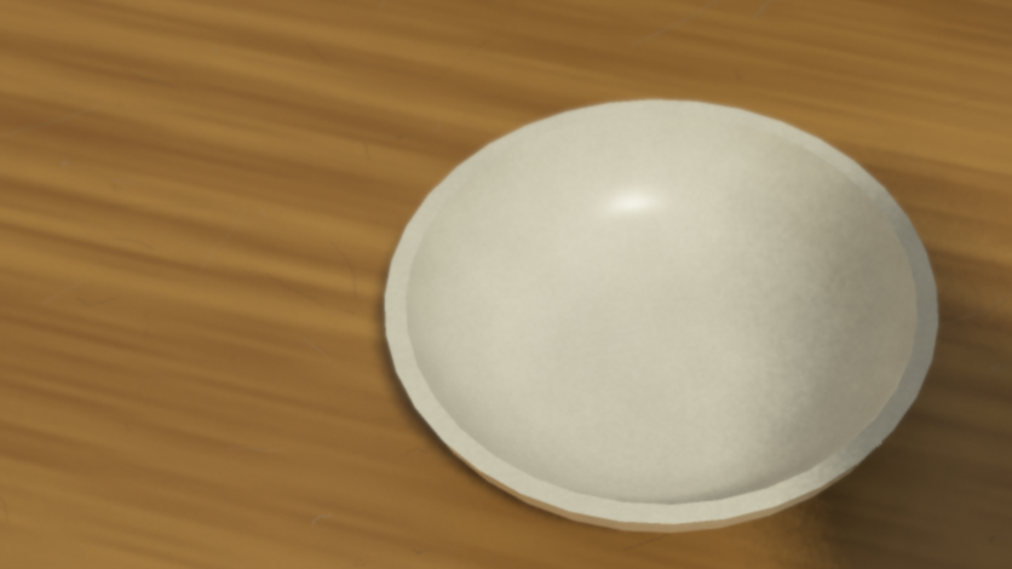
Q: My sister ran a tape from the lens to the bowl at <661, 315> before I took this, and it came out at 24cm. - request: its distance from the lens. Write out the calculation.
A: Distance from the camera = 24.0 cm (as stated)
No estimate is needed, so the answer is 24.0 cm.
